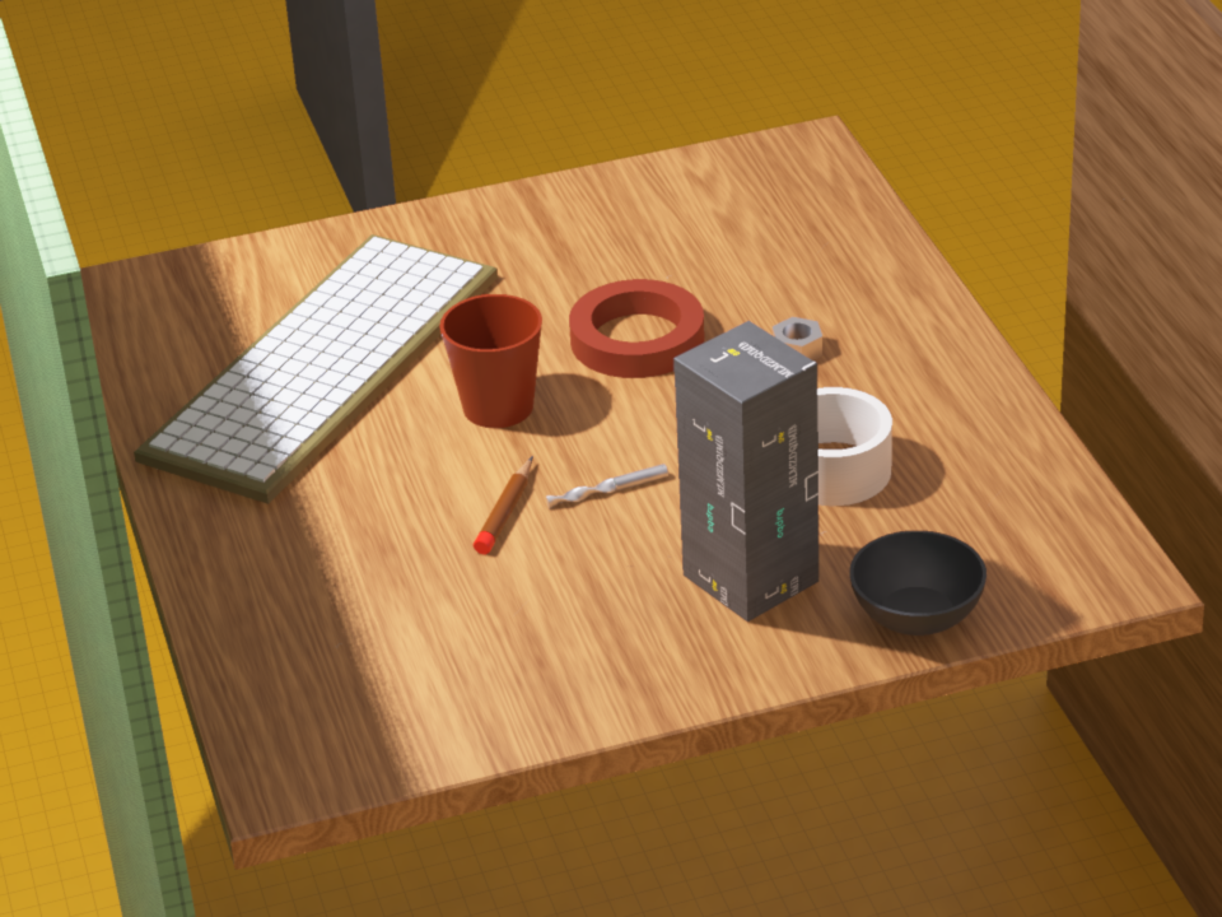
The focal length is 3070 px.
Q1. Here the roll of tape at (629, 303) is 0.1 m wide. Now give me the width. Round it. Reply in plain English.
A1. The width across the roll of tape at (629, 303) works out to 0.1 m.

